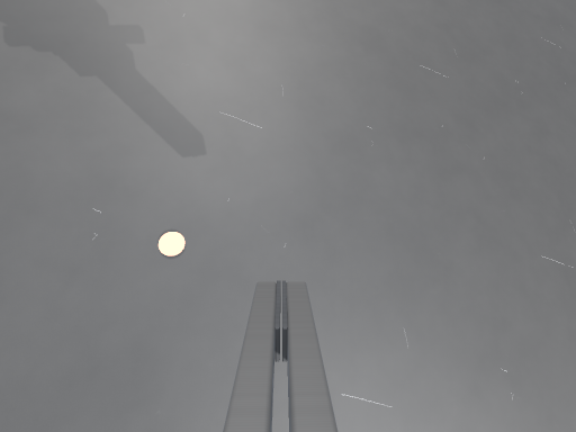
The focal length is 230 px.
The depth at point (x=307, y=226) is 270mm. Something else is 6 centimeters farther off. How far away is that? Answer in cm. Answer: 33 centimeters
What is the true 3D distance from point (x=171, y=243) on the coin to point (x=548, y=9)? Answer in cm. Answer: about 91.7 centimeters
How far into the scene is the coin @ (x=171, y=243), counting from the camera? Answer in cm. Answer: about 23.4 centimeters
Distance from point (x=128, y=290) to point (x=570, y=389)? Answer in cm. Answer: about 52.7 centimeters
